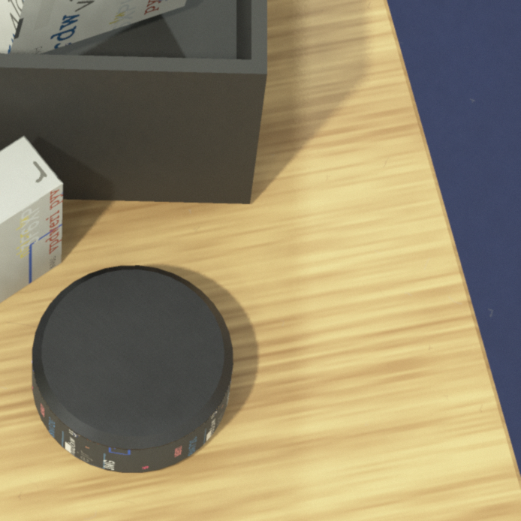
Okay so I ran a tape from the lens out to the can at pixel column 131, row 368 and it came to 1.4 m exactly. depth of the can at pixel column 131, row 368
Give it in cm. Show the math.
Distance from the camera ≈ 140.0 cm (given)
Answer: 140.0 cm
